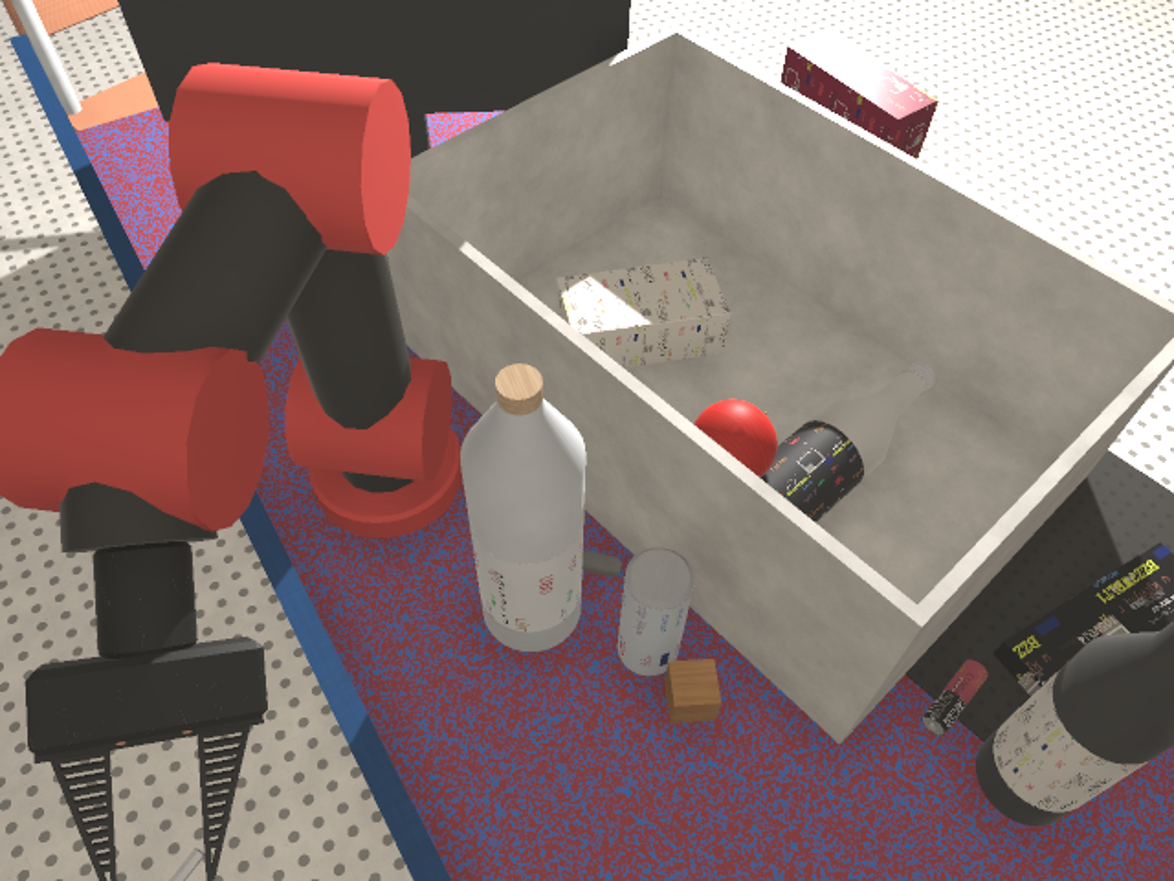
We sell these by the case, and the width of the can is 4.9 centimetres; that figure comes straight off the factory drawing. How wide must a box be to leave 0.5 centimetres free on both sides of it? That would be 5.9 centimetres.
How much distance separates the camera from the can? 69.7 centimetres from the camera.
